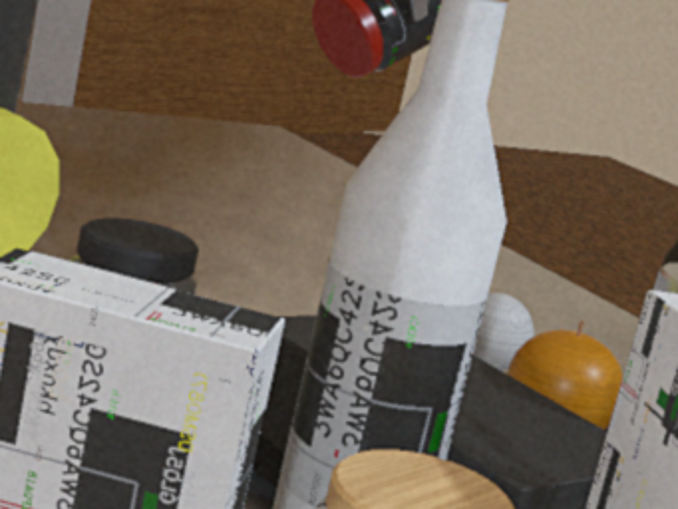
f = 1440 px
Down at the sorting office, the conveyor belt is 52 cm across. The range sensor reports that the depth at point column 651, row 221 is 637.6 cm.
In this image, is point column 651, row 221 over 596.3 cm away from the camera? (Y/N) Y.
